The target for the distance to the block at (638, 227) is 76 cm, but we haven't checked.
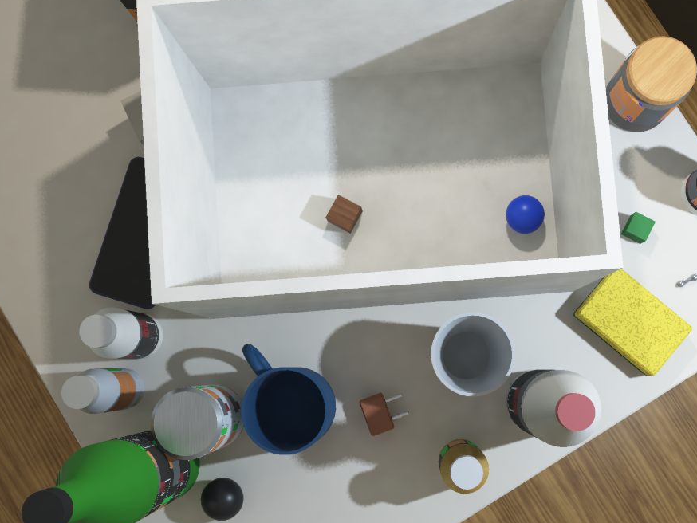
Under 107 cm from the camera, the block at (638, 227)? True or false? True.
